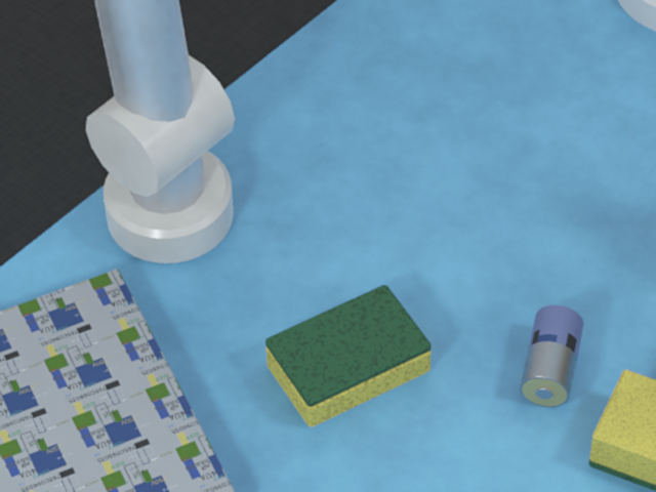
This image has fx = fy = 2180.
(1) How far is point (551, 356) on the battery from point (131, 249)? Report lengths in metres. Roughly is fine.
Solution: 0.3
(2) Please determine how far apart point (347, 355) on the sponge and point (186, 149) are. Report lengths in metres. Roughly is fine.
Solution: 0.2
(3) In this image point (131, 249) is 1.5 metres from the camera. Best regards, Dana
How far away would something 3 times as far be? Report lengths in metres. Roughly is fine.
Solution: 4.5
